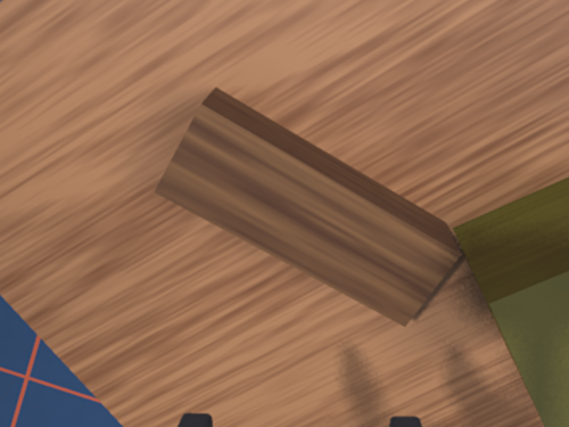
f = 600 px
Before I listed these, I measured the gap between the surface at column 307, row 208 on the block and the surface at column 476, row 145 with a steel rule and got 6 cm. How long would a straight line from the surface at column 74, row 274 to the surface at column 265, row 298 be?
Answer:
It comes to 7 cm.
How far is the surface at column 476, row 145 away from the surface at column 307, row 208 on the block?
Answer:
I get 6 cm.
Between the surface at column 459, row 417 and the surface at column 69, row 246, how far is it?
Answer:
Straight line: 16 cm.
